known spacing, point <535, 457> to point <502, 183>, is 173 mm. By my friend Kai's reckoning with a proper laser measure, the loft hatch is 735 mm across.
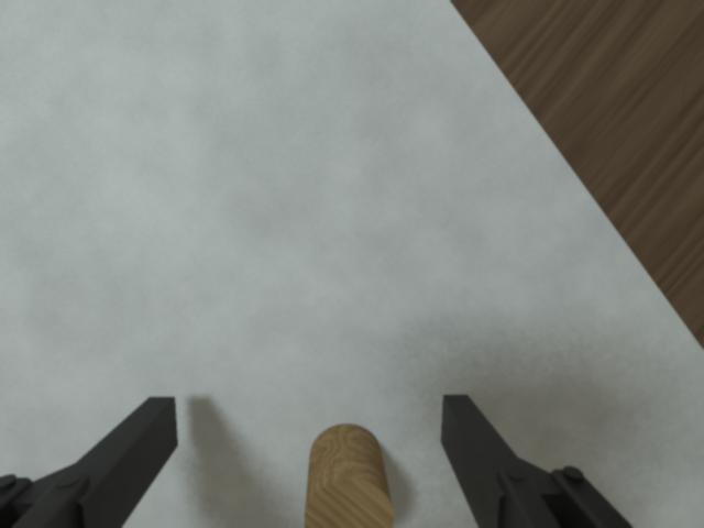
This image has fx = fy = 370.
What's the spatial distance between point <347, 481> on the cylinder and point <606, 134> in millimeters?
231
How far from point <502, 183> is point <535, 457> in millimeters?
173
